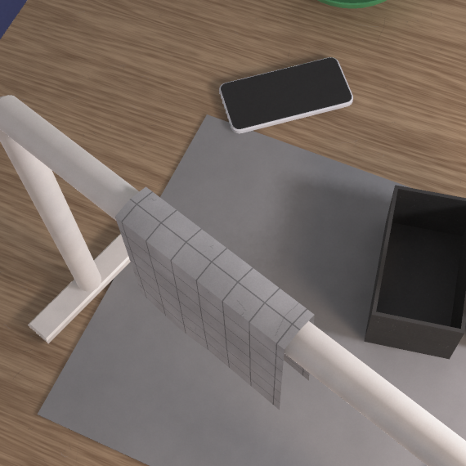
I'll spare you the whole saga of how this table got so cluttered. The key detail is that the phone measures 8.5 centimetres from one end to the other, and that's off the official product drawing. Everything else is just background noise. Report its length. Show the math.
Physical size = 8.5 cm (given)
So the length is 8.5 cm.
